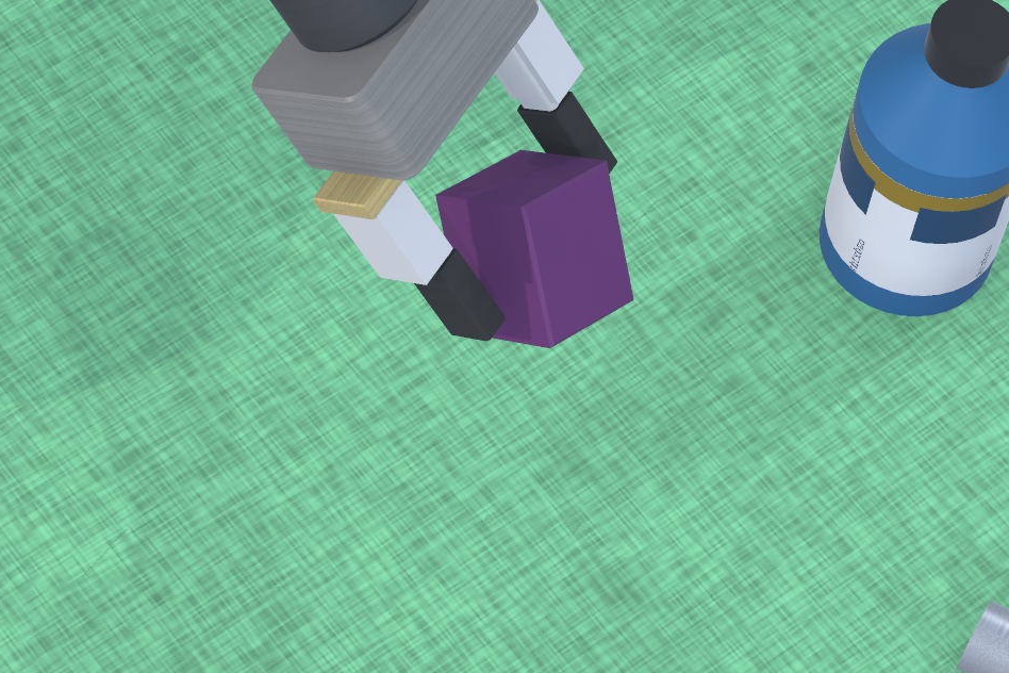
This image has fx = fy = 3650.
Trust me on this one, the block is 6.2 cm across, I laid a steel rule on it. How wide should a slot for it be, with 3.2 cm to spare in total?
That would be 9.4 cm.
